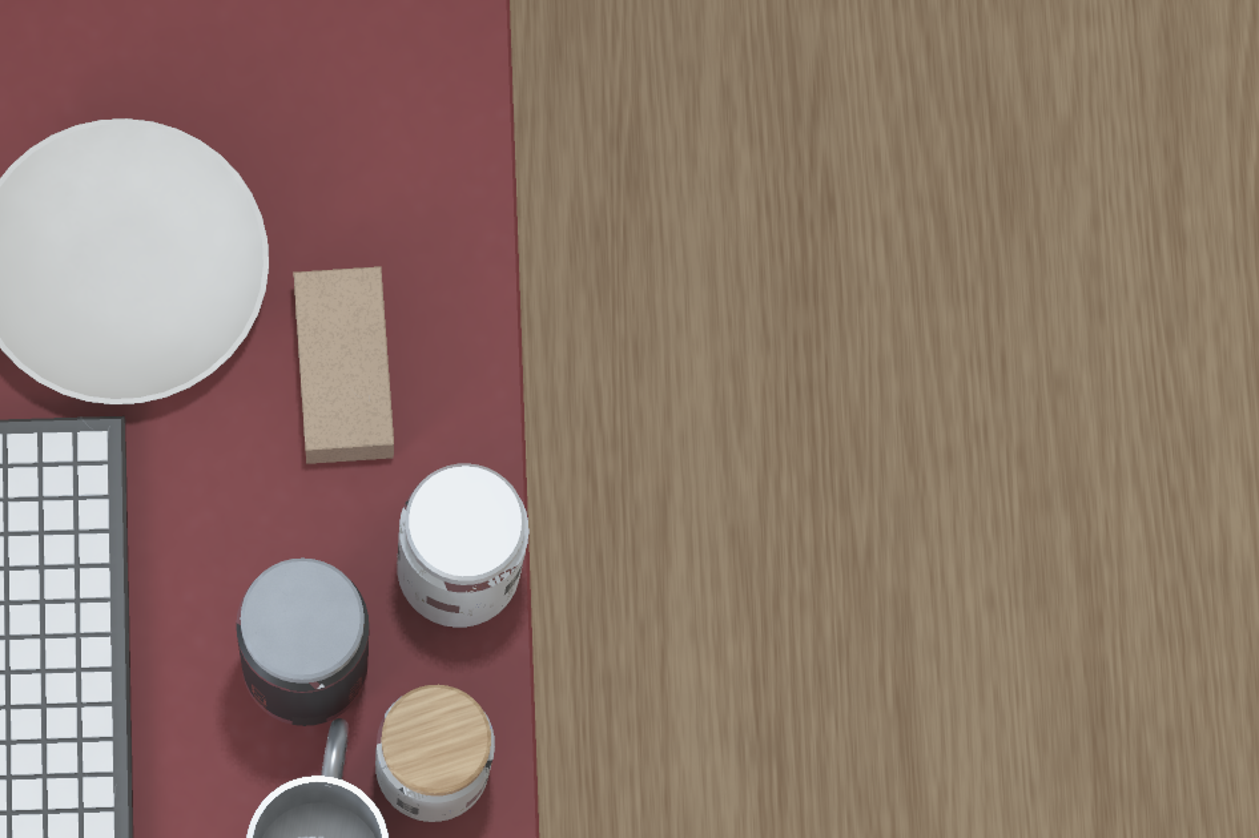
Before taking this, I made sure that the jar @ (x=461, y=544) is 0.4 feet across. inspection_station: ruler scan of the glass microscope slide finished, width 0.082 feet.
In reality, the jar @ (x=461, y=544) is 0.4 feet wide.
